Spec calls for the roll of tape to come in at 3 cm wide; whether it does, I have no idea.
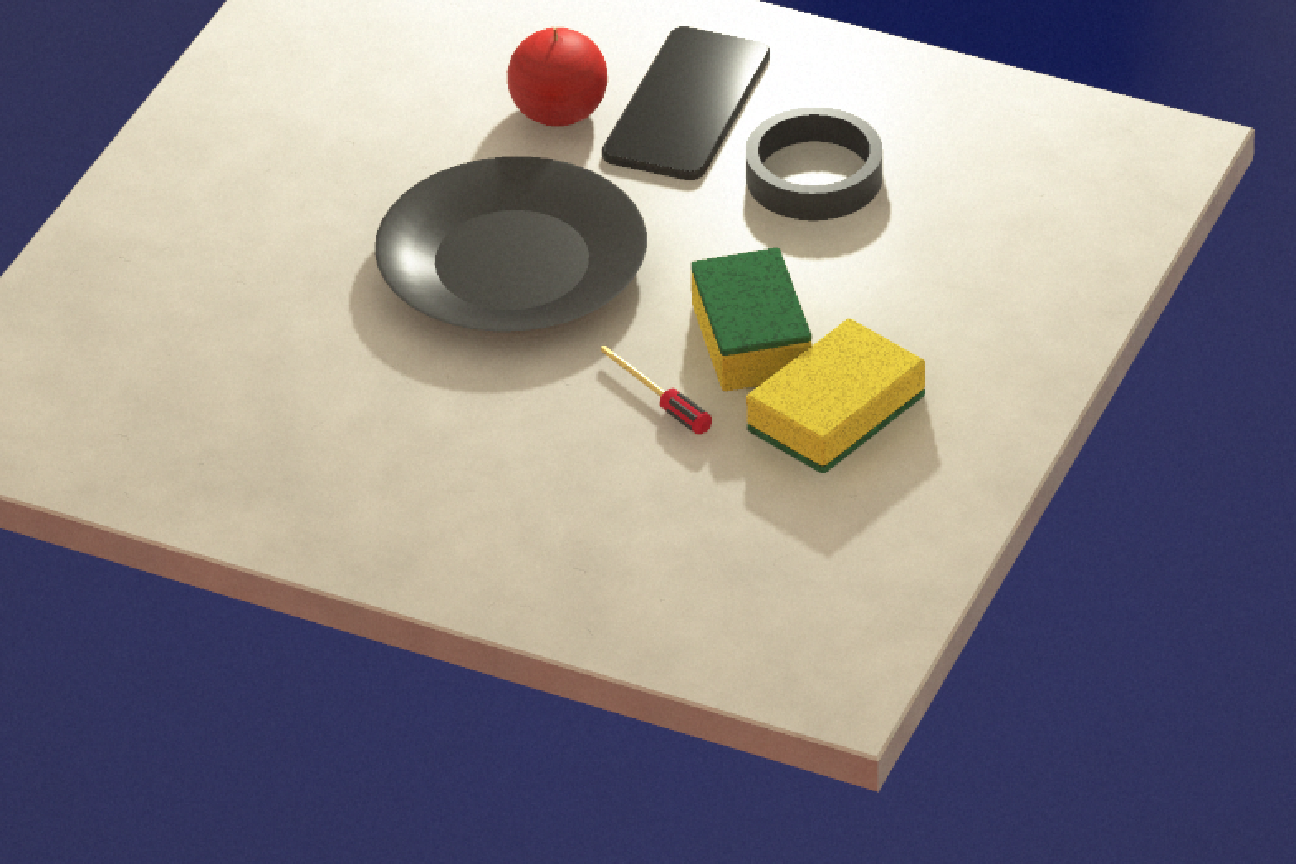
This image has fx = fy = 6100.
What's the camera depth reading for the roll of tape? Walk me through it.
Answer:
Actual size ≈ 9.2 cm
Edges: (745, 163), (881, 163)
Size in the image = 881 - 745 = 136 px
Depth = focal length * actual size / size in the image = 6100 * 9.2 / 136 = 412.6 cm
